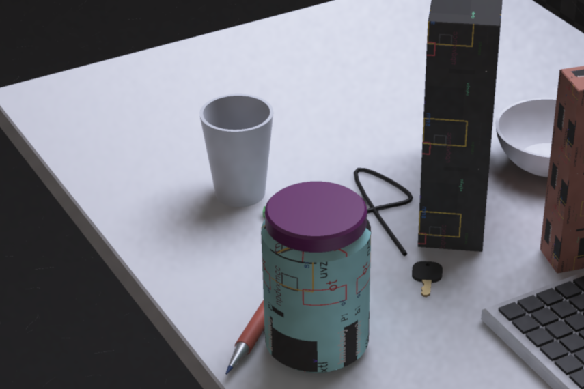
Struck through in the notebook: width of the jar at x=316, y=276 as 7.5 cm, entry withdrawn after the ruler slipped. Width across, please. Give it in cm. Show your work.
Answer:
Distance from the camera ≈ 107.0 cm
Edges: (263, 276), (369, 276)
Apparent span = 369 - 263 = 106 px
Focal length ≈ 1410 px
Actual span = distance from the camera · apparent span / focal length = 107.0 · 106 / 1410 = 8.0 cm
